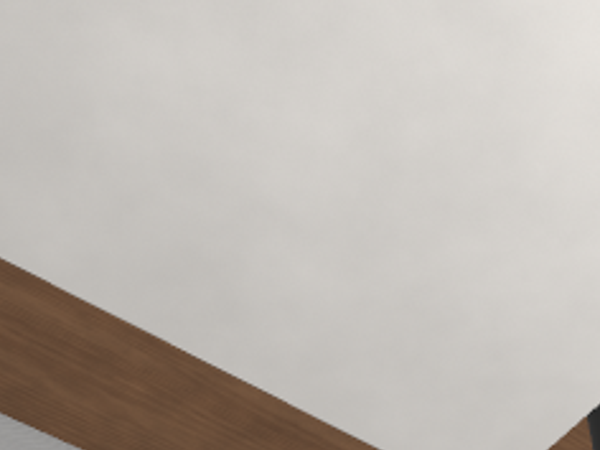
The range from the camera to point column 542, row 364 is 16.4 inches.
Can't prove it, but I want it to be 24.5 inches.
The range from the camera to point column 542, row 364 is 16.4 inches.
